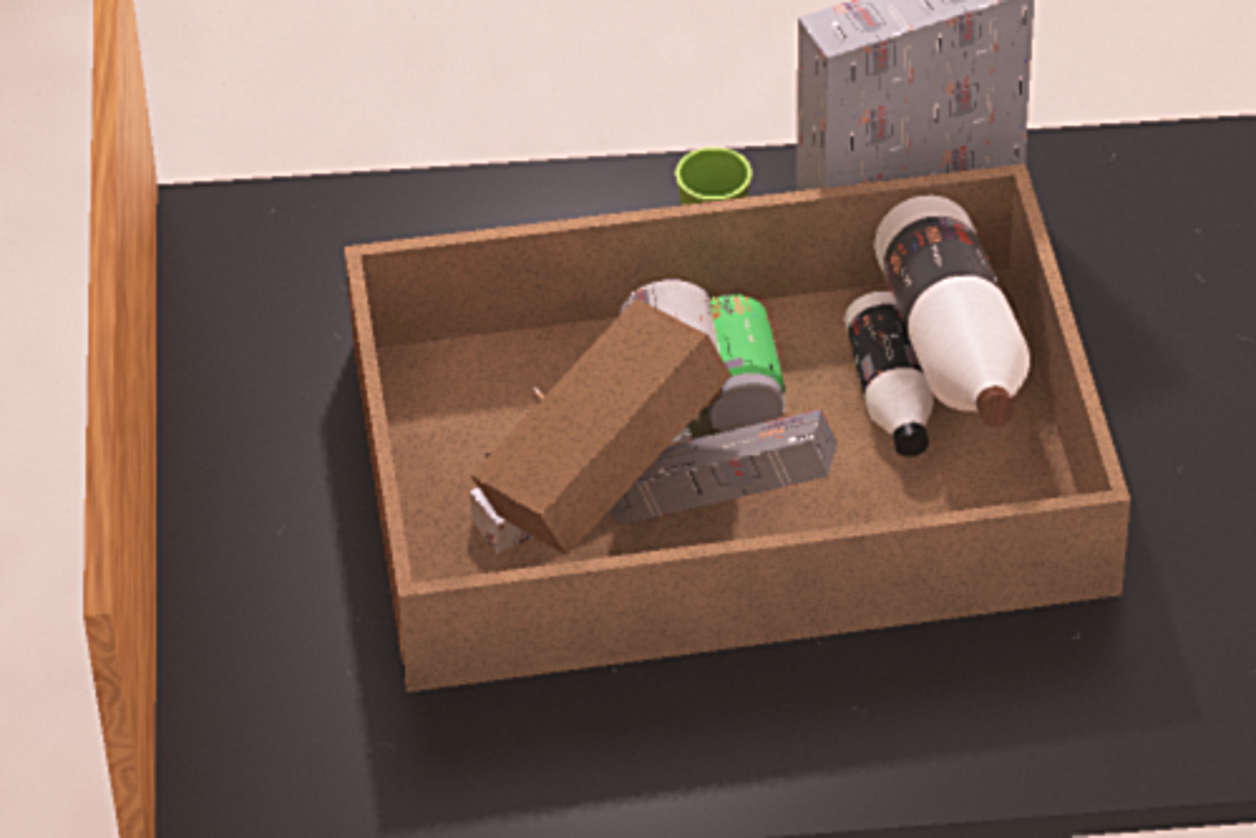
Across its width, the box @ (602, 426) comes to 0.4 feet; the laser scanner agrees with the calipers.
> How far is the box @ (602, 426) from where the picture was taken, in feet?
13.9 feet
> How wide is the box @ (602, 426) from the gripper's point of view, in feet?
0.4 feet
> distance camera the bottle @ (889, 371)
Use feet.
14.6 feet
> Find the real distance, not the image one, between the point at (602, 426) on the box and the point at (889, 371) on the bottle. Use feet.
1.2 feet
